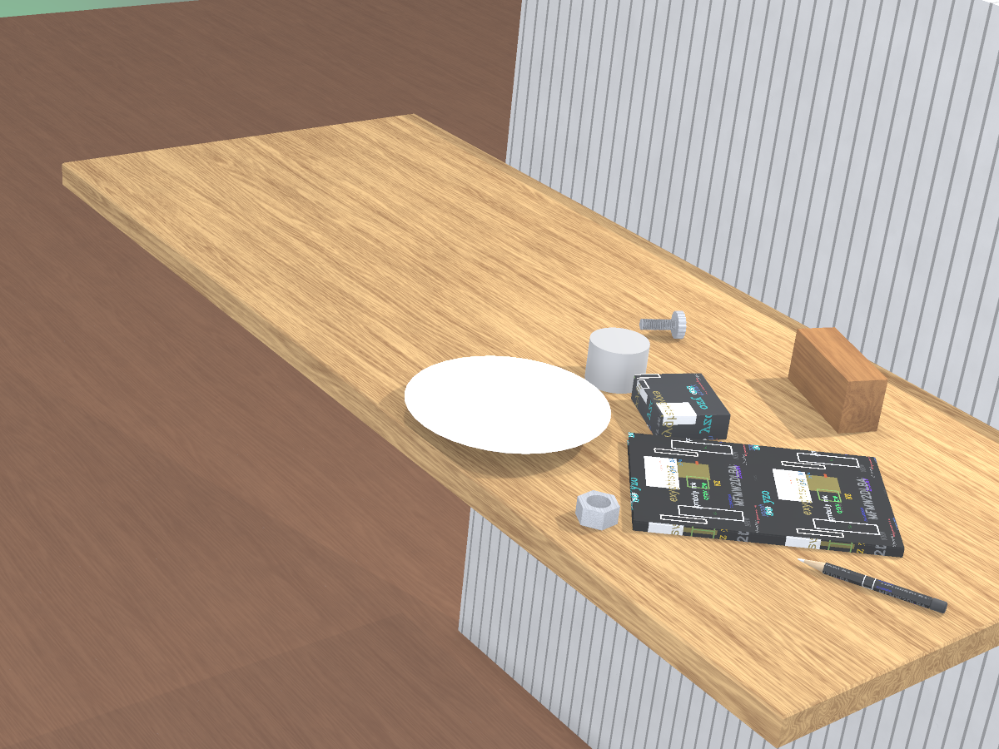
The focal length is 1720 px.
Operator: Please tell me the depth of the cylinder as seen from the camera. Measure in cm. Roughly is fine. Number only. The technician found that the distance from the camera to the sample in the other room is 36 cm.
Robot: 163
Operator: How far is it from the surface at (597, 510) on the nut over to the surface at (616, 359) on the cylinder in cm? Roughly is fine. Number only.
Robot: 25
